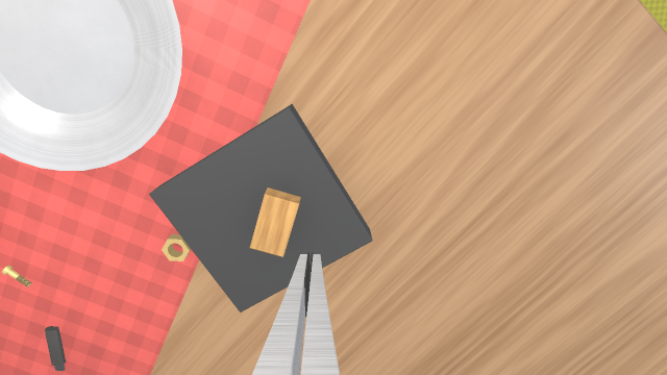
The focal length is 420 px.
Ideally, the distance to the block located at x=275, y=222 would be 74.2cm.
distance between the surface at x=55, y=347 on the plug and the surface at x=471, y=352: 36.7cm
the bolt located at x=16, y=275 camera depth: 35cm
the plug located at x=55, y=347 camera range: 37.1cm
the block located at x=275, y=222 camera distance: 30cm
